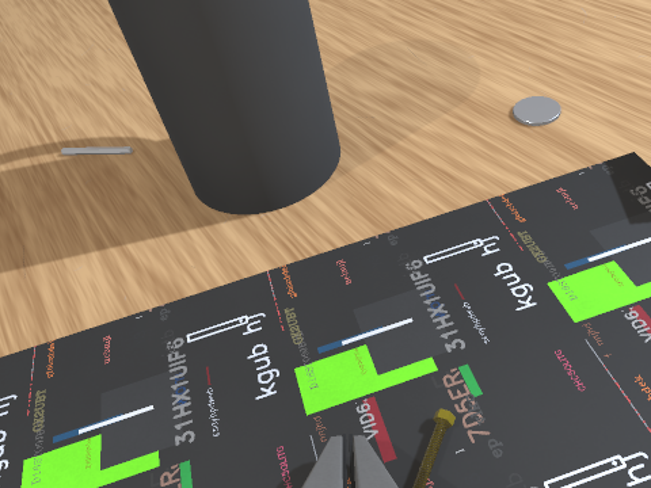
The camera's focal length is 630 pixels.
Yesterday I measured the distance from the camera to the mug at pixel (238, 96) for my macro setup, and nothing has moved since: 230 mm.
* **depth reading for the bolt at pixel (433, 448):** 157 mm.
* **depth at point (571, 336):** 175 mm.
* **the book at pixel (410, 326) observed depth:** 189 mm.
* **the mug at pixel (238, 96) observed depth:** 230 mm.
